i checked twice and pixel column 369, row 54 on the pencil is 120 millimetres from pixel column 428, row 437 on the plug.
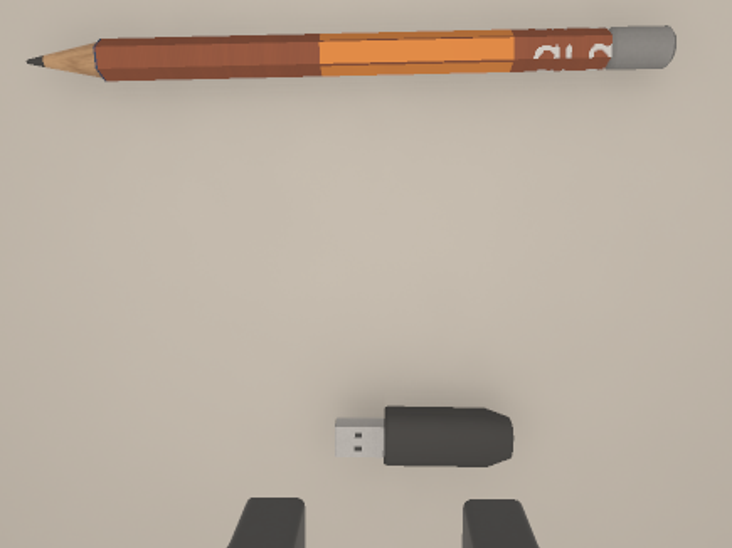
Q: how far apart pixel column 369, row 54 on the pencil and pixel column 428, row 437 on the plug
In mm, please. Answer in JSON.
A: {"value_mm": 120}
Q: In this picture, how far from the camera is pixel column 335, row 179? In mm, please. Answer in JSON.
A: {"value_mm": 193}
